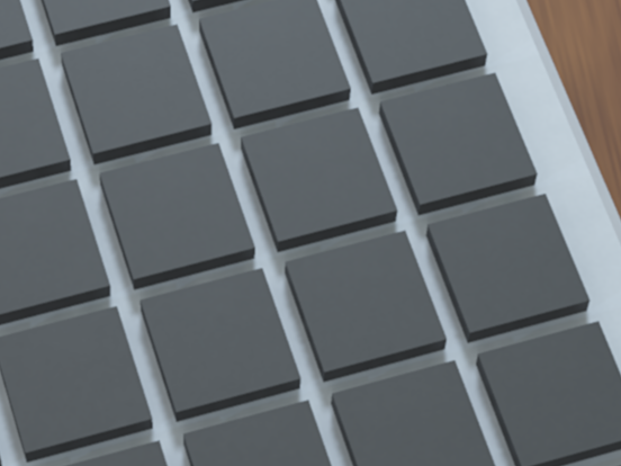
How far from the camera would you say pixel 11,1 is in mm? ~351 mm
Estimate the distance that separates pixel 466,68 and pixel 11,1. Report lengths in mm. ~61 mm
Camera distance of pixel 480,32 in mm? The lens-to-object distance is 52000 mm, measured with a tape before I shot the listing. Roughly 355 mm. The 52000 mm figure must have the wrong number or unit.
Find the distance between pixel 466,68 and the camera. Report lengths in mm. ~351 mm
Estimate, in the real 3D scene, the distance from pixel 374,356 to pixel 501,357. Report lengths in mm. ~16 mm
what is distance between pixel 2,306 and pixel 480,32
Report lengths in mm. ~76 mm
